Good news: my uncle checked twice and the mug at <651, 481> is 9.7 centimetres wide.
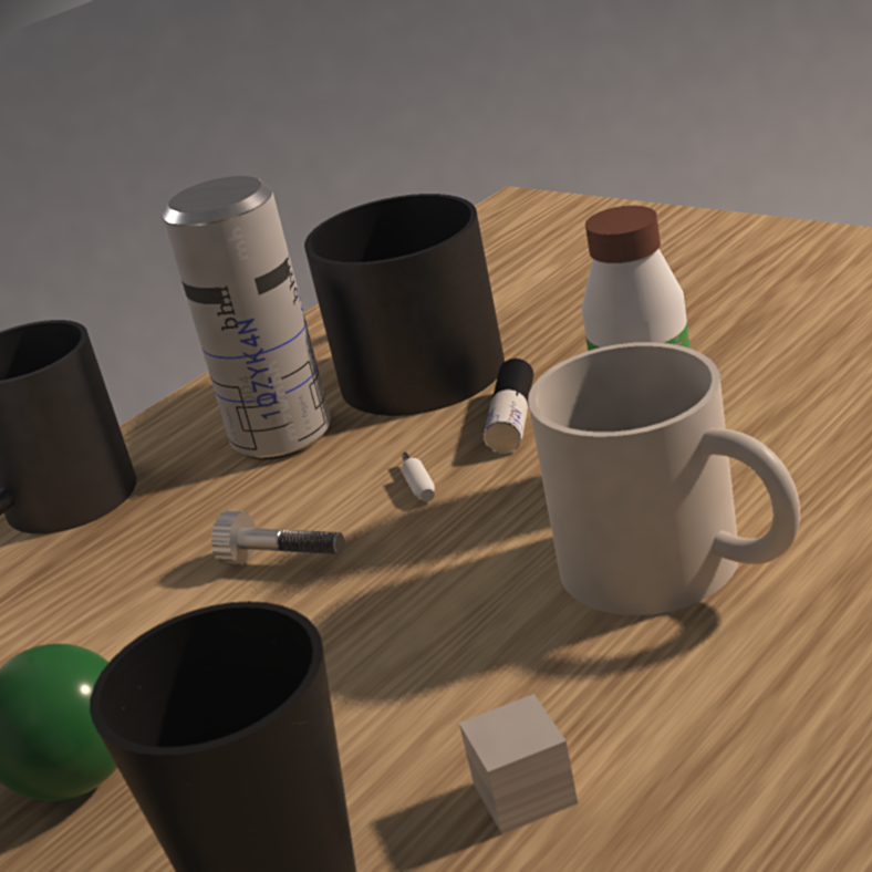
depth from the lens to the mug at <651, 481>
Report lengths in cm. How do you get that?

Real span ≈ 9.7 cm (your figure)
Opposite edges: (546, 495), (774, 454)
Span in pixels = √((774 - 546)² + (495 - 454)²) = 232 px
Focal length ≈ 1500 px
Distance = focal length · real span / span in pixels = 1500 · 9.7 / 232 = 62.7 cm
